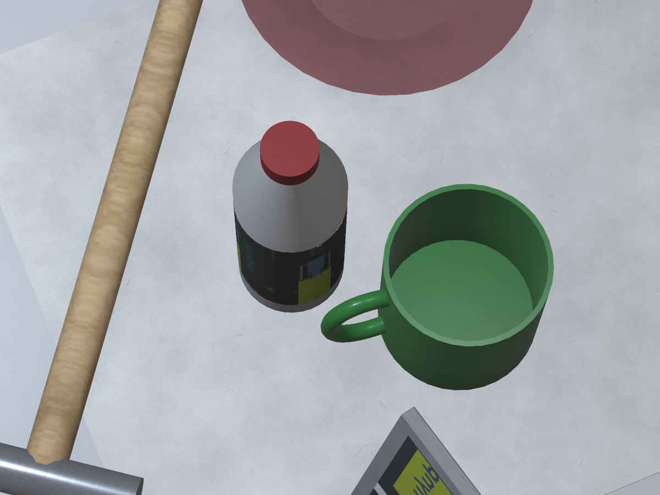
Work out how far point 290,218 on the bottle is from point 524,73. 9.6 inches
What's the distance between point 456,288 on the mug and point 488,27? 6.4 inches
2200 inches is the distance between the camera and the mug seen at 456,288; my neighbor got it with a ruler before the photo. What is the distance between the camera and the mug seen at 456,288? I think there's been a mix-up: it looks like 52.1 inches, not 2200 inches.
